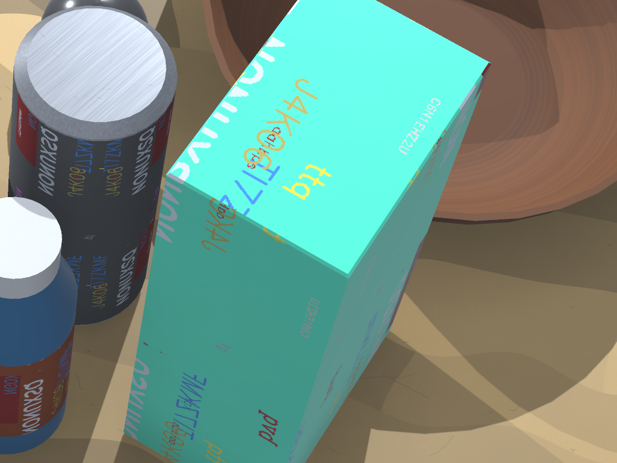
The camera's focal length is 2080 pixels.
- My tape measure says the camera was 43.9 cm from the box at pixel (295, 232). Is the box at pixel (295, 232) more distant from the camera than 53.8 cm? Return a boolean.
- false
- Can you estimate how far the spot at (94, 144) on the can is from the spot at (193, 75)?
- 13.1 cm
